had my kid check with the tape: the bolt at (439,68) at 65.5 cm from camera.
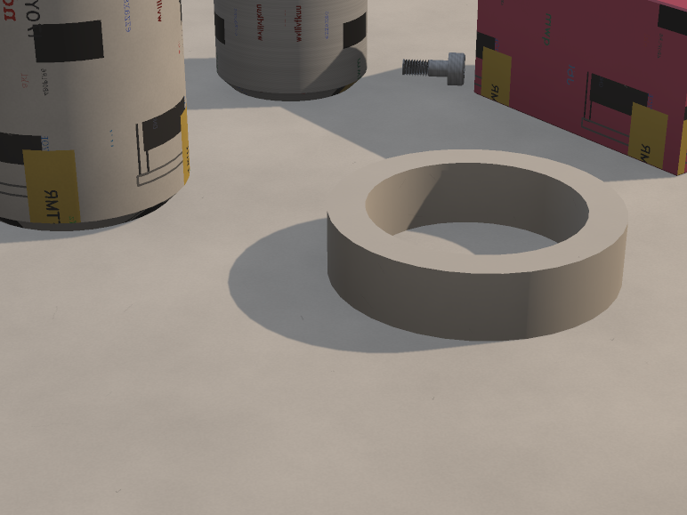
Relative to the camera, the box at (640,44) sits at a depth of 56 cm.
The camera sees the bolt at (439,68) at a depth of 65.5 cm.
